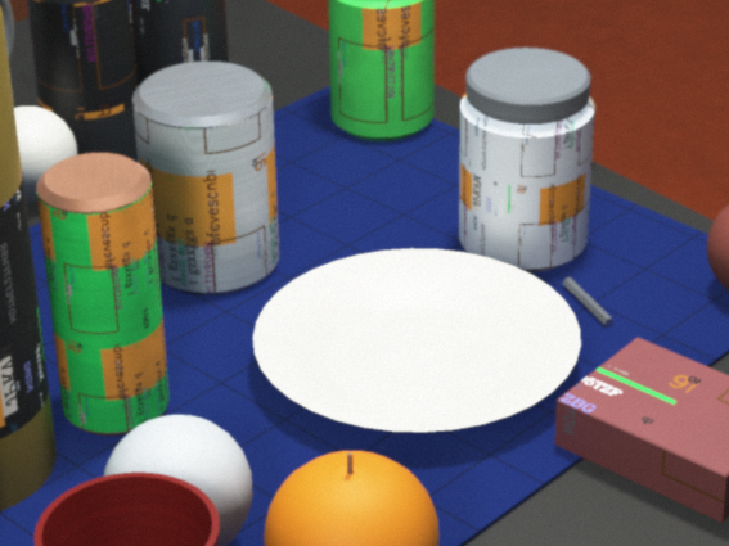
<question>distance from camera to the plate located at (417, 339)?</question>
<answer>1027 millimeters</answer>
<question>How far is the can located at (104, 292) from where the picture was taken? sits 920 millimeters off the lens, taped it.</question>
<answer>920 millimeters</answer>
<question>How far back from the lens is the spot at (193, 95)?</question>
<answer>1039 millimeters</answer>
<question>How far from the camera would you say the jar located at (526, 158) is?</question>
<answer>1045 millimeters</answer>
